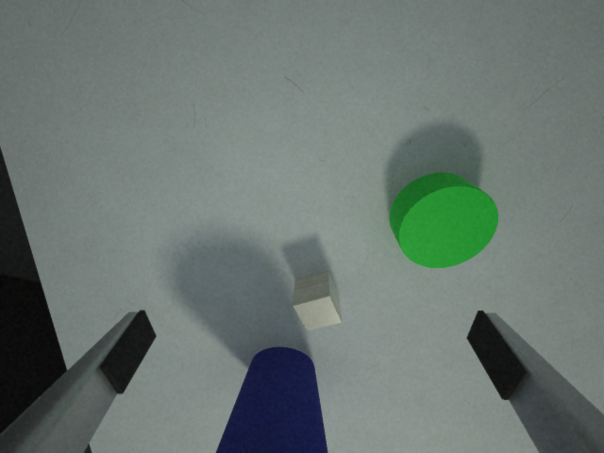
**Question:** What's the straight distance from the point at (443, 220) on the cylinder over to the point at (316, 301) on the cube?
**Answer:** 8.9 cm.

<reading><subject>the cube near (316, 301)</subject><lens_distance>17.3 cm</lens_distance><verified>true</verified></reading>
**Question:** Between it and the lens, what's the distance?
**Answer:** 17.3 cm.

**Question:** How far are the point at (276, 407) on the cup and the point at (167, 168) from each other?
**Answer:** 17.3 cm.

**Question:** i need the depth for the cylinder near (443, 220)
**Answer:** 14.6 cm.

